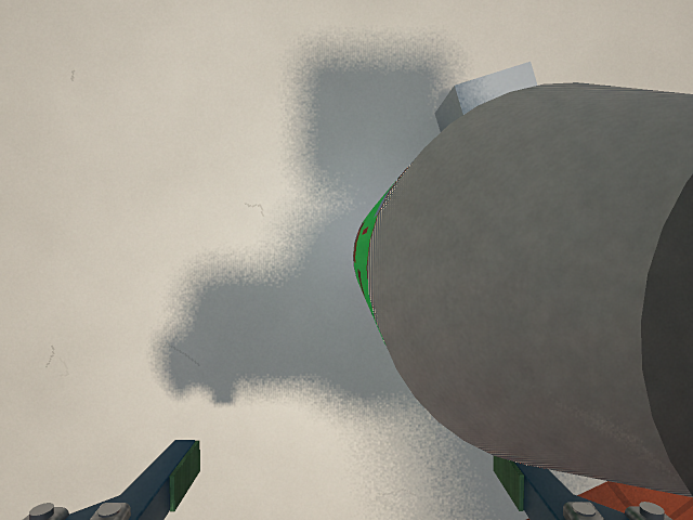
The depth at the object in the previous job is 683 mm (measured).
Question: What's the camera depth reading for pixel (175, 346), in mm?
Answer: Around 171 mm

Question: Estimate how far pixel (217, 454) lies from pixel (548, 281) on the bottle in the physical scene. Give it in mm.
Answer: Around 173 mm

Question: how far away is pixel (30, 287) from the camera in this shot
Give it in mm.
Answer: Around 170 mm

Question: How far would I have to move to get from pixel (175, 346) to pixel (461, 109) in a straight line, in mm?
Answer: Around 138 mm

